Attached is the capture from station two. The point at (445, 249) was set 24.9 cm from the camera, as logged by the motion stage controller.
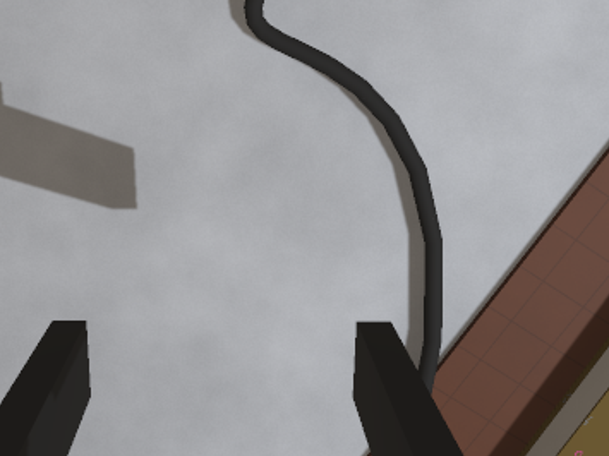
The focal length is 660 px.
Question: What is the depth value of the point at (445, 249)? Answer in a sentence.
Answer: Relative to the camera, the point at (445, 249) sits at a depth of 24.9 cm.

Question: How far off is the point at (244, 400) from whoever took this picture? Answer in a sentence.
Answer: The z-distance from the camera to the point at (244, 400) is 25.8 cm.

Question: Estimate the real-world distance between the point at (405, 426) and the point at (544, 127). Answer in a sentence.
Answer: The direct distance between the point at (405, 426) and the point at (544, 127) works out to 15.7 cm.

